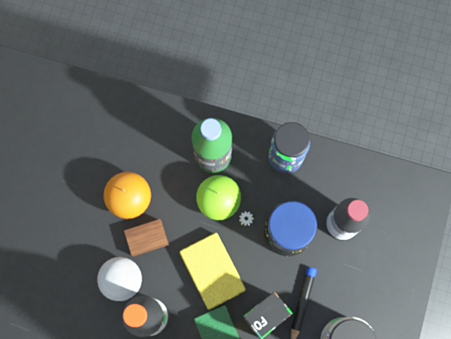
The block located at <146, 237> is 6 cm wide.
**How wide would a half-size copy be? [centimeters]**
3 cm.

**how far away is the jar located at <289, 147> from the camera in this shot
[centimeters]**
153.4 cm.

